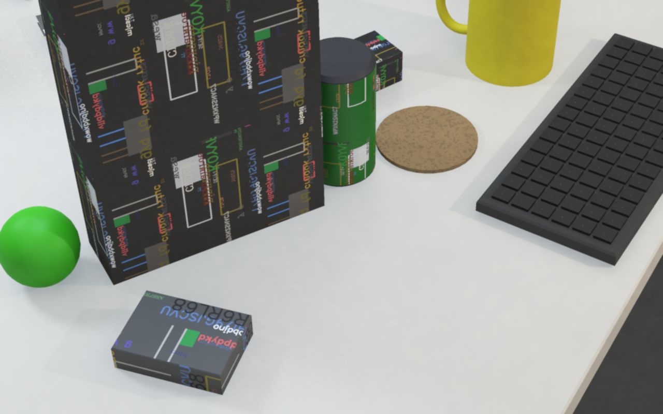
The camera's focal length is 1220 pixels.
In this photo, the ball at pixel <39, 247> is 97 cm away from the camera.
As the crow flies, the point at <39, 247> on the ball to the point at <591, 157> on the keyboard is 49 cm.
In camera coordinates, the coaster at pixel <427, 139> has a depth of 114.2 cm.
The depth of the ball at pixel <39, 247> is 97 cm.
